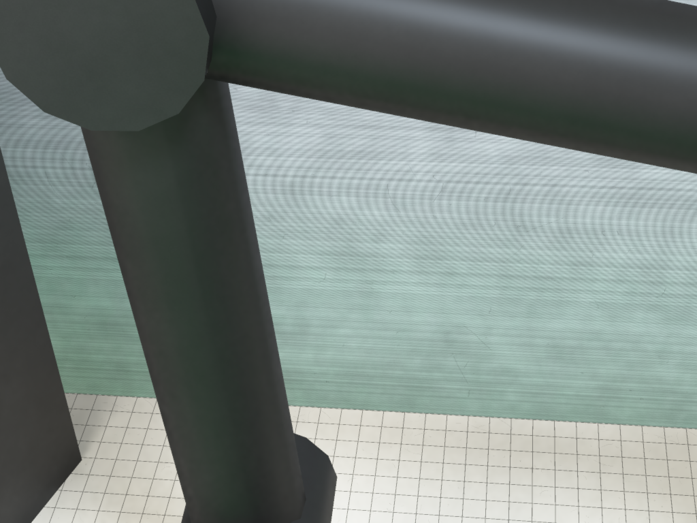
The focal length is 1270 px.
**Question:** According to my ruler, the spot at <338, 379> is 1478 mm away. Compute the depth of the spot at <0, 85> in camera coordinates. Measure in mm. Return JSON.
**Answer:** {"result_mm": 1268}

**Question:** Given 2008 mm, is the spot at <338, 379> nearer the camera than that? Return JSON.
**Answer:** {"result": true}

